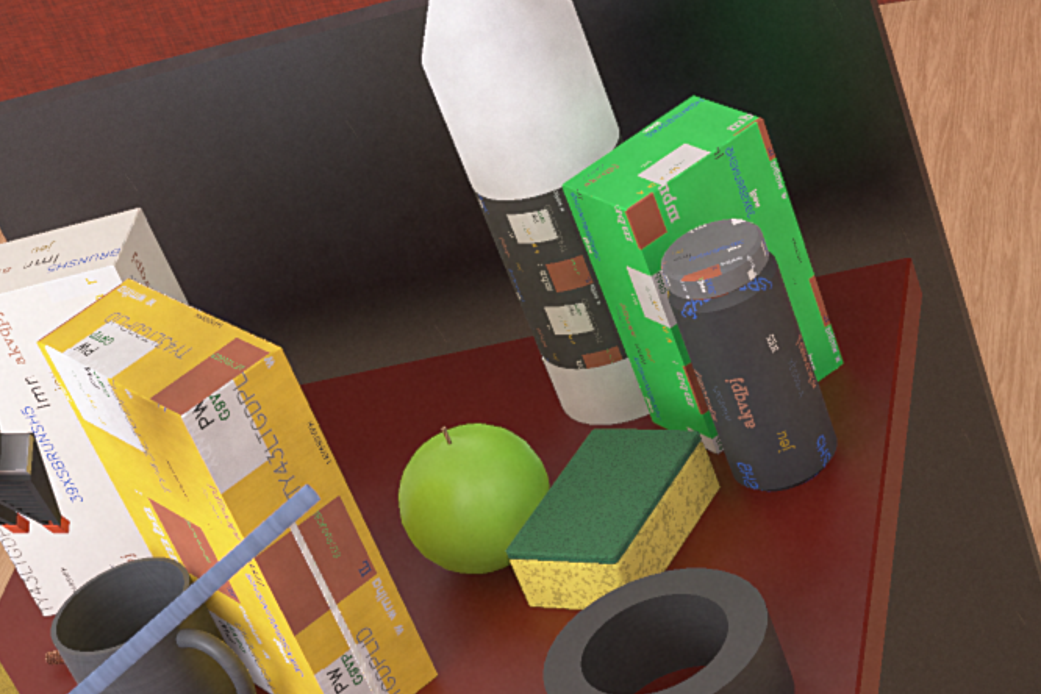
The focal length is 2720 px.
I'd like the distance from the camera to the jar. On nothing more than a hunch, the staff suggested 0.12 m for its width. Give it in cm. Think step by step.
Actual span ≈ 5.9 cm
Edge pixels: (696, 373), (803, 337)
Apparent span = √((803 - 696)² + (373 - 337)²) = 113 px
Depth = focal length × actual span / apparent span = 2720 × 5.9 / 113 = 142.0 cm
